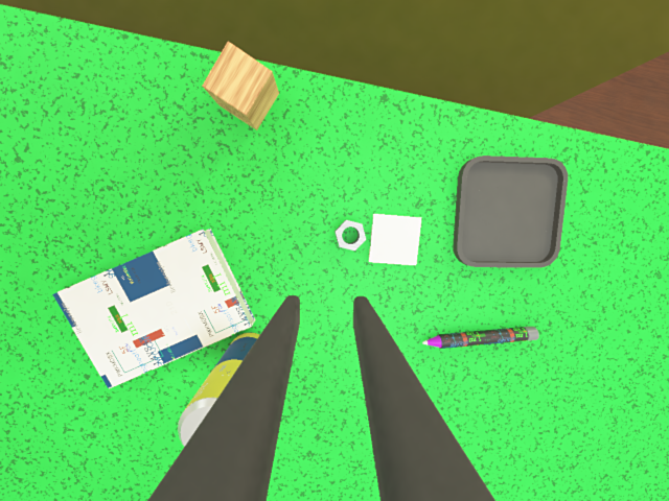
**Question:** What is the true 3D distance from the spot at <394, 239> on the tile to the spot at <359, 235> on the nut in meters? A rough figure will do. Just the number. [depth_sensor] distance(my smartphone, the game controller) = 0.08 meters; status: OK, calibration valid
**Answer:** 0.05

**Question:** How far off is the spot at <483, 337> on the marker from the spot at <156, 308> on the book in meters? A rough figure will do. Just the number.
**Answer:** 0.39

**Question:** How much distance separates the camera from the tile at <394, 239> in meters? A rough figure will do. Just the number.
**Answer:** 0.34

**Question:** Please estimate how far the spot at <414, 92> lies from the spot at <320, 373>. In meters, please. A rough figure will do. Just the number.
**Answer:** 1

